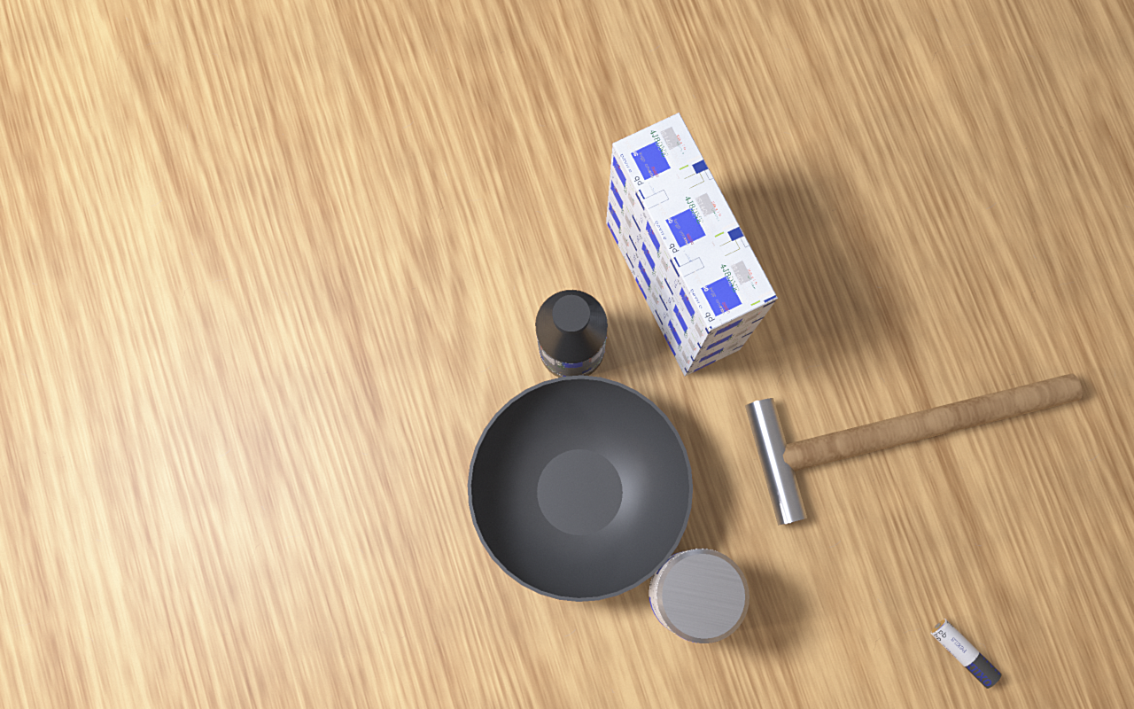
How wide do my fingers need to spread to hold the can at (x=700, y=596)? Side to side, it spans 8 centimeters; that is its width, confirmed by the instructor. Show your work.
True span = 8.0 cm (from the question)
No estimate is needed, so the answer is 8.0 cm.
